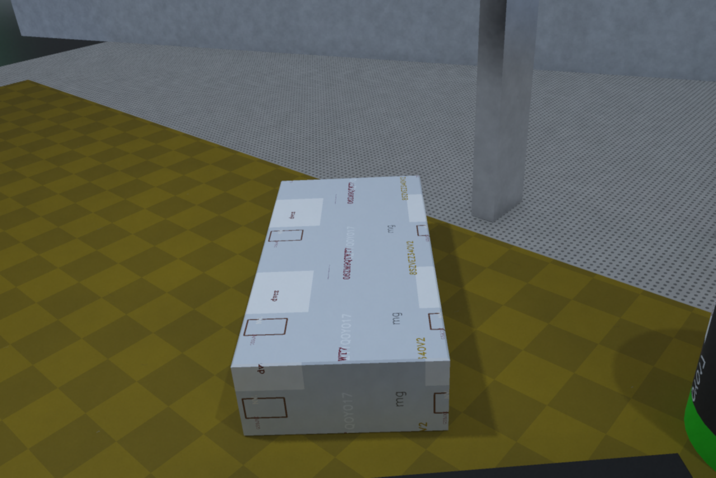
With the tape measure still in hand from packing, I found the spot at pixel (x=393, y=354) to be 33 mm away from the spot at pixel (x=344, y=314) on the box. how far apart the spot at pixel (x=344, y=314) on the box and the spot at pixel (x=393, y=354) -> 33 mm
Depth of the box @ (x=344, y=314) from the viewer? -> roughly 276 mm
